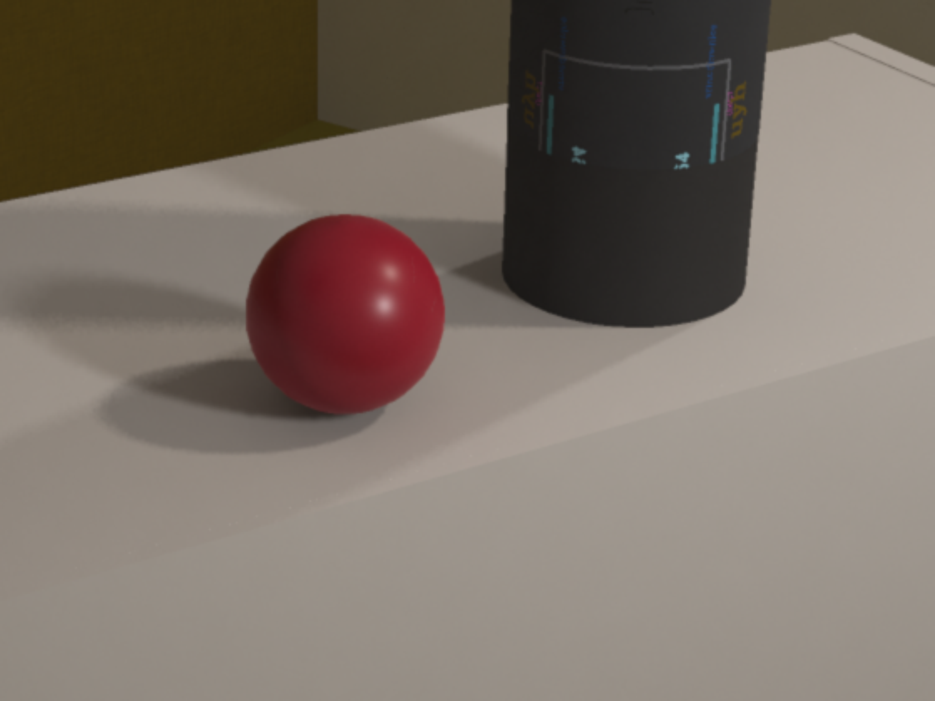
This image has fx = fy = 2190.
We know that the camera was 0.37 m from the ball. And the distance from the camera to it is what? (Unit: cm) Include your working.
Depth = 37.0 cm, as given
No estimate is needed, so the answer is 37.0 cm.
